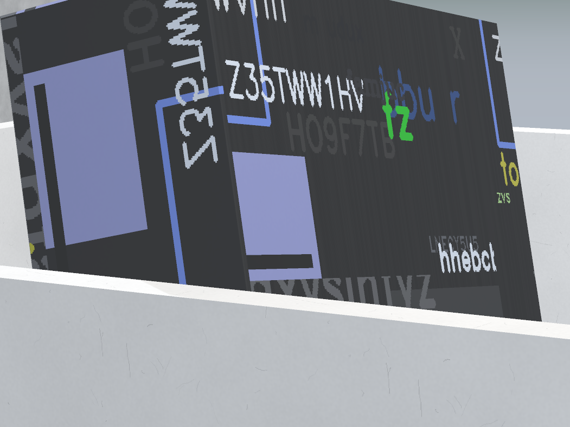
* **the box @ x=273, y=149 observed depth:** 50 cm.
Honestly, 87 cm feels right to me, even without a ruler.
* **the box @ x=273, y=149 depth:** 50 cm.
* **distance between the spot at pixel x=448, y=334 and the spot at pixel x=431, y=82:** 21 cm.
